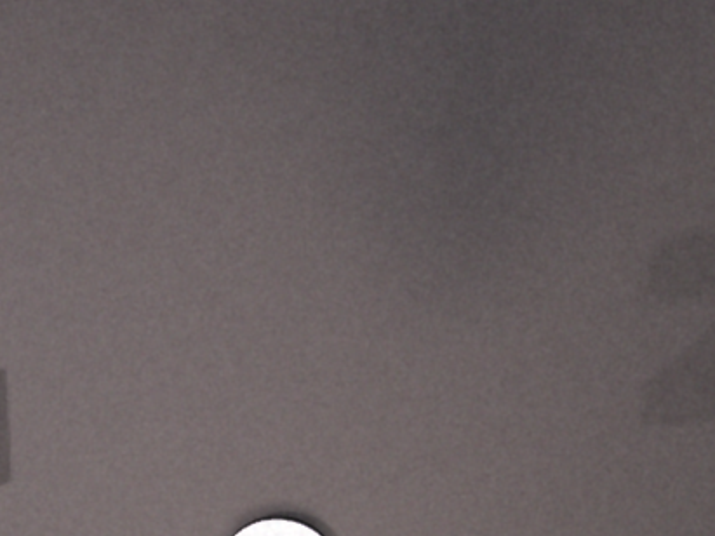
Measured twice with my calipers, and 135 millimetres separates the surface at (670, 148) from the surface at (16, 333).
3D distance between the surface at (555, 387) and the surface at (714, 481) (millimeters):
45
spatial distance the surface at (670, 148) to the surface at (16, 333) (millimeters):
135
